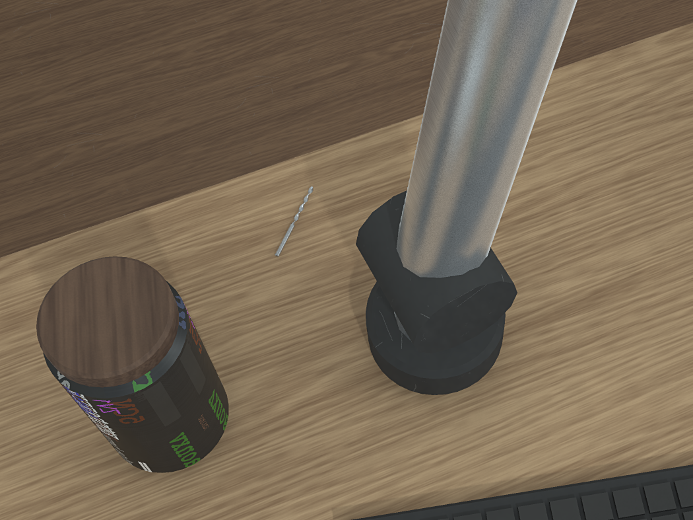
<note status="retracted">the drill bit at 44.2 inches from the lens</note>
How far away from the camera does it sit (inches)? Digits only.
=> 28.2
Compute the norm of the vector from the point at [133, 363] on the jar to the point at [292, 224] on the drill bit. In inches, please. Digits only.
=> 8.9
